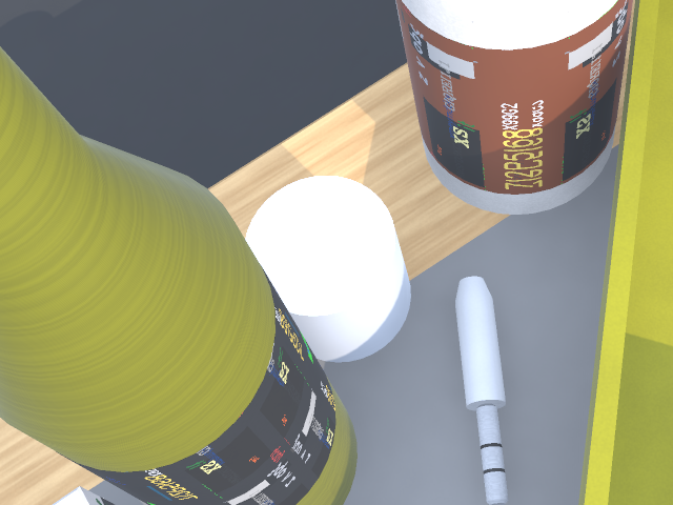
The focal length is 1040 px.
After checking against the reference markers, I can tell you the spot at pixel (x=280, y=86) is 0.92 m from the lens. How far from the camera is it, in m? 0.92 meters
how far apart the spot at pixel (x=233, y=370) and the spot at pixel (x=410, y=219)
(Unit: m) 0.164 meters
